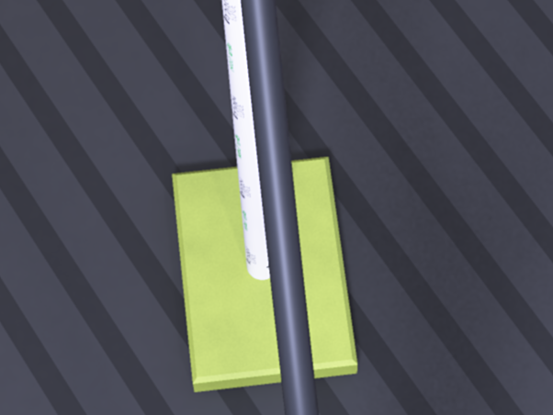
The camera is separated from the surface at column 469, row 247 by 0.79 m.
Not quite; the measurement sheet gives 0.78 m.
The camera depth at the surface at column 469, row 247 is 0.78 m.
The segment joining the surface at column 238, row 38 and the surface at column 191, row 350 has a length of 0.21 m.
